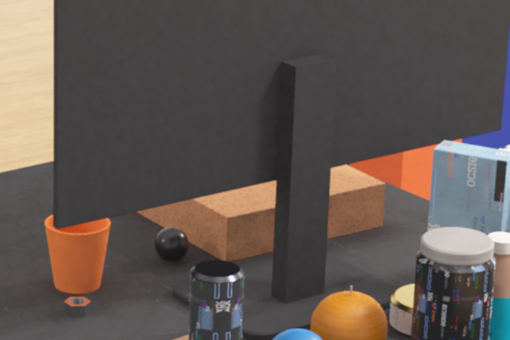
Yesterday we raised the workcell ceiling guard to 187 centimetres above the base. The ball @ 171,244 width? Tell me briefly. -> Probably around 4 centimetres.
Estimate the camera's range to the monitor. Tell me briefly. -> Roughly 223 centimetres.
